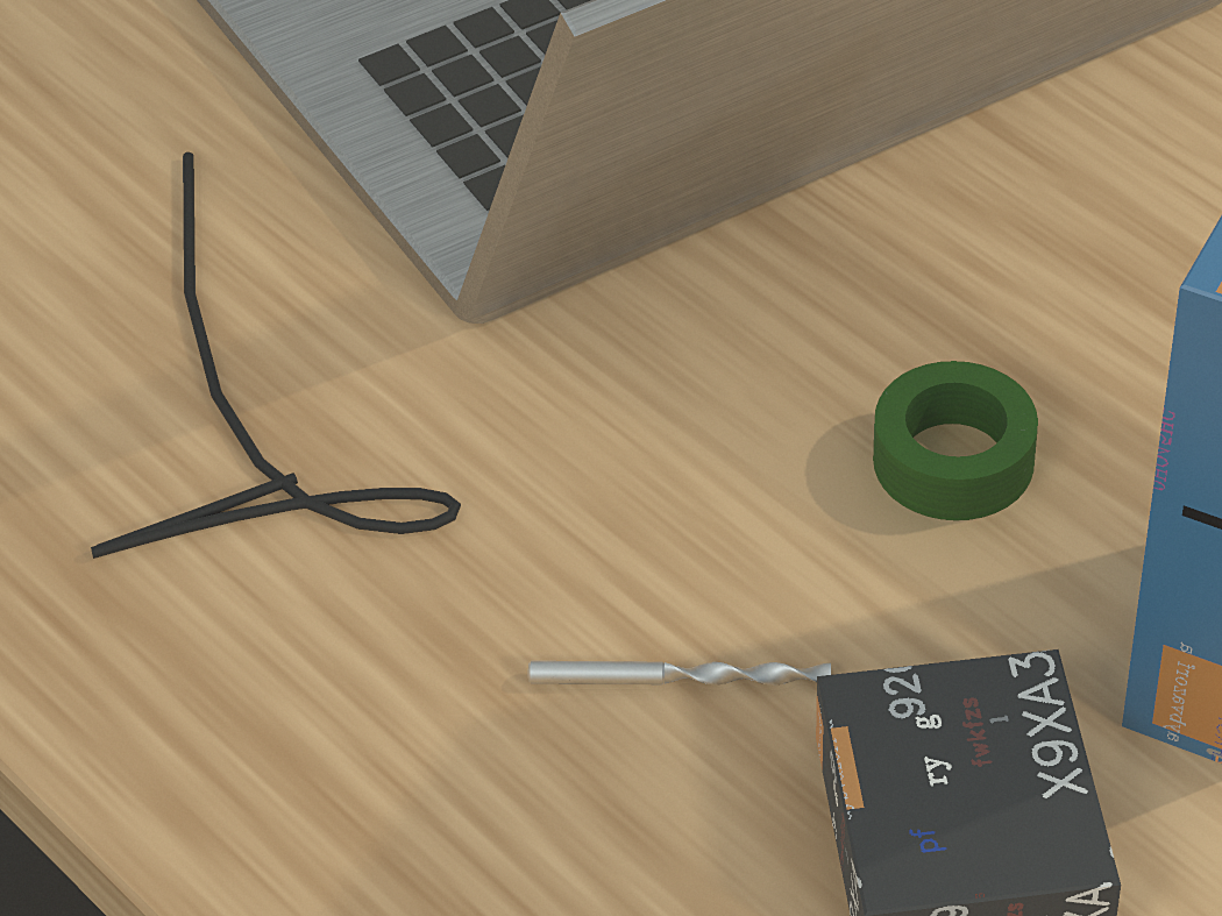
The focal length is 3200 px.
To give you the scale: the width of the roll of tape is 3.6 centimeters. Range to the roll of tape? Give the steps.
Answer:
True size ≈ 3.6 cm (given)
Edge pixels: (875, 437), (1035, 443)
Apparent size = √((1035 - 875)² + (443 - 437)²) = 160 px
Distance from the camera = focal length · true size / apparent size = 3200 · 3.6 / 160 = 72.0 cm
